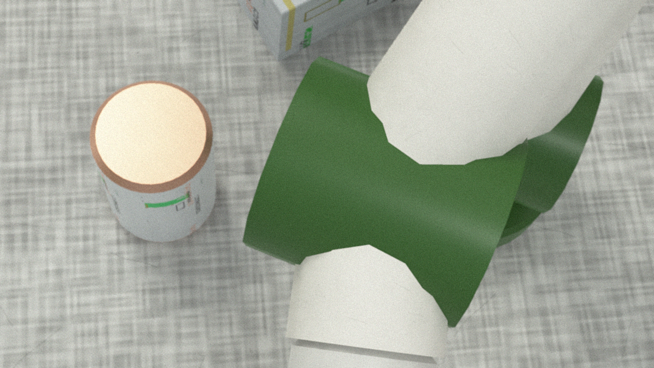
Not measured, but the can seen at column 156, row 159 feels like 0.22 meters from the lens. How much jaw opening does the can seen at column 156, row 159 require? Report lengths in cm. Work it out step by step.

Distance from the camera: about 61.0 cm
Edge pixels: (101, 179), (213, 142)
Apparent size = sqrt((213 - 101)^2 + (179 - 142)^2) = 118 px
Focal length: about 1010 px
Actual size = distance from the camera * apparent size / focal length = 61.0 * 118 / 1010 = 7.1 cm
